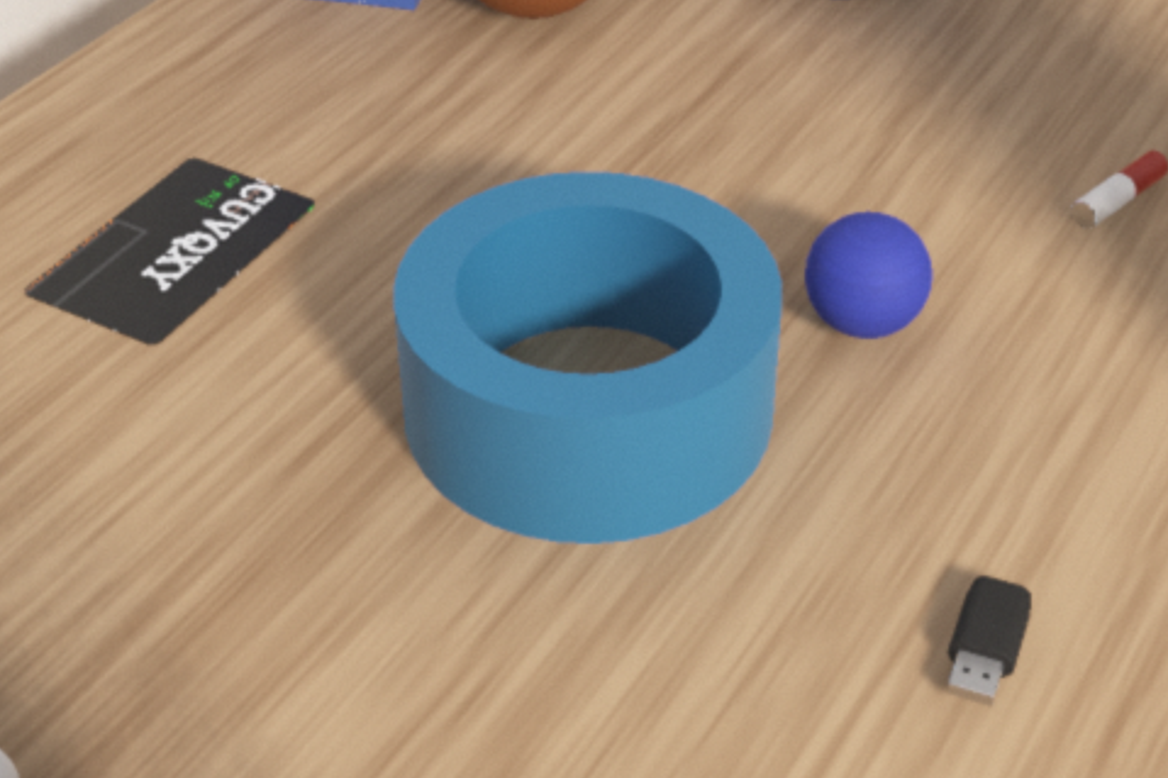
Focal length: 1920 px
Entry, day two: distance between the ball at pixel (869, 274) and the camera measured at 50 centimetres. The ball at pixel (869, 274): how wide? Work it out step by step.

Depth ≈ 50.0 cm (as stated)
Endpoints: (805, 275), (930, 275)
Apparent span = 930 - 805 = 125 px
Real span = depth · apparent span / focal length = 50.0 · 125 / 1920 = 3.3 cm
